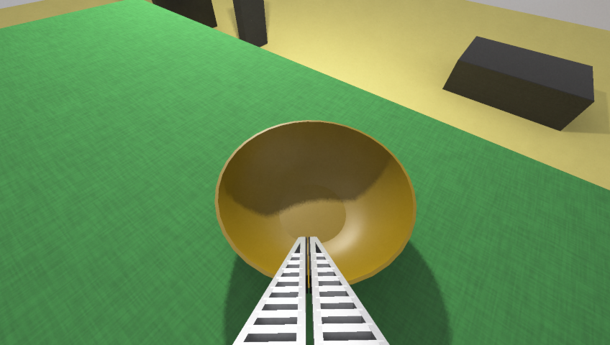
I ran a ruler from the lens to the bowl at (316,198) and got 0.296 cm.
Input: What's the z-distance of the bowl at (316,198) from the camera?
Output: That 0.296 cm doesn't fit this picture. I'd estimate 0.296 metres.
